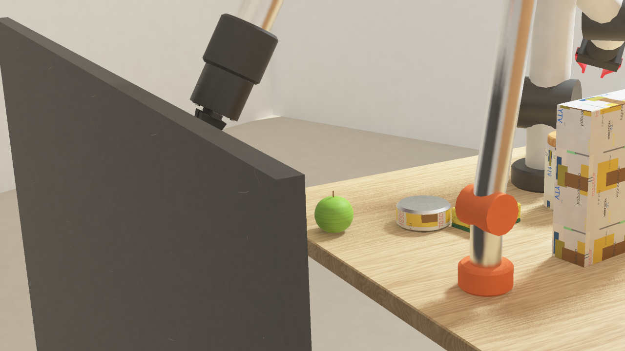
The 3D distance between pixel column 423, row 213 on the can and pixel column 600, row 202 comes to 27.3 cm.
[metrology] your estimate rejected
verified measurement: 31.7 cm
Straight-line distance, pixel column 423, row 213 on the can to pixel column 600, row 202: 31.7 cm.
